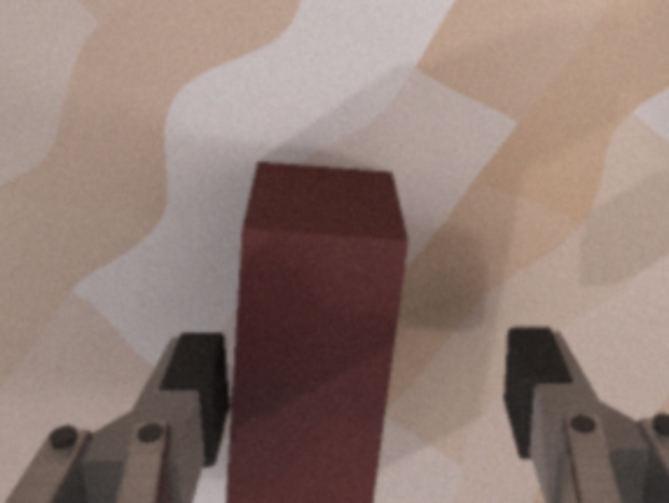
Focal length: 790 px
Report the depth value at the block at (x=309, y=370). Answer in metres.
0.17m, roughly.
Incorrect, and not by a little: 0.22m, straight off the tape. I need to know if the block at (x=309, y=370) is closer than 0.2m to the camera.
no
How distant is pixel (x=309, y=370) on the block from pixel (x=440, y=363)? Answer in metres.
It comes to 0.07m.
